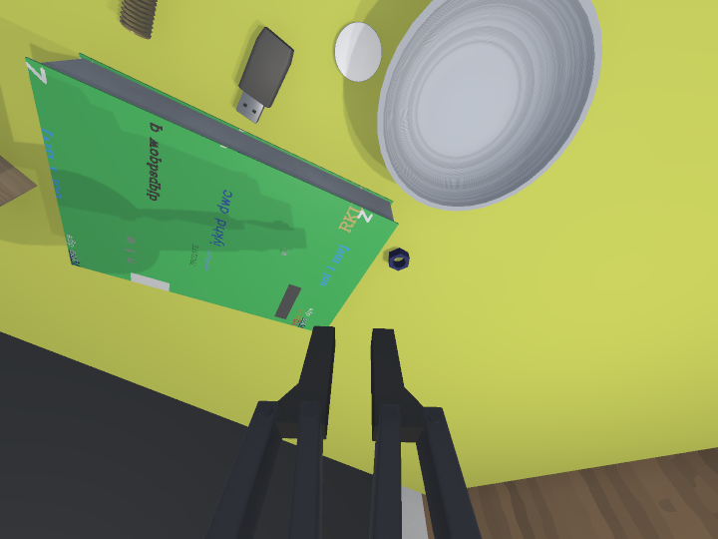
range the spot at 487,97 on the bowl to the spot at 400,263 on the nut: 12.6 cm
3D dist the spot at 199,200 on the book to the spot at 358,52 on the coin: 11.9 cm
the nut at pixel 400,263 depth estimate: 23.4 cm
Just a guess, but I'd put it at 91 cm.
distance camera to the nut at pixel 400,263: 23.4 cm
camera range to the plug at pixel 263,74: 14.3 cm
